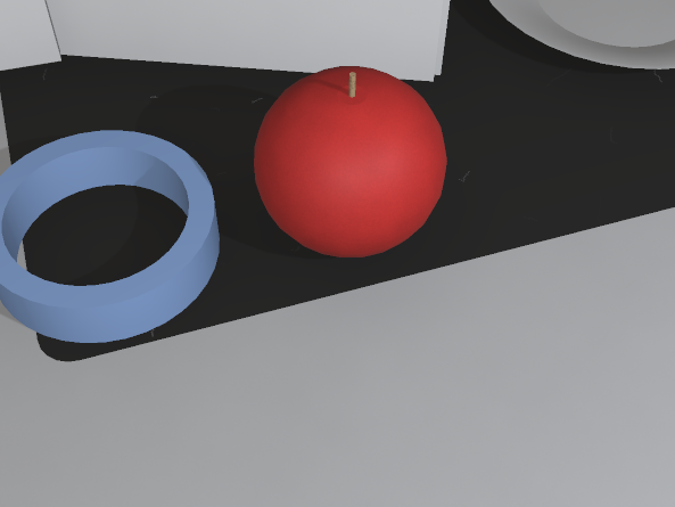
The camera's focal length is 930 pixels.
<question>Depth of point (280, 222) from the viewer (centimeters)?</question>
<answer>37.2 centimeters</answer>
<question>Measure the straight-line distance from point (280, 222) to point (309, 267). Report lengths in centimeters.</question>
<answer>3.1 centimeters</answer>
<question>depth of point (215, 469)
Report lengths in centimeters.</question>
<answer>33.6 centimeters</answer>
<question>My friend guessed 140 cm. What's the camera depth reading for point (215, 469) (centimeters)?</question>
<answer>33.6 centimeters</answer>
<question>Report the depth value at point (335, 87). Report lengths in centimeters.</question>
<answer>35.8 centimeters</answer>
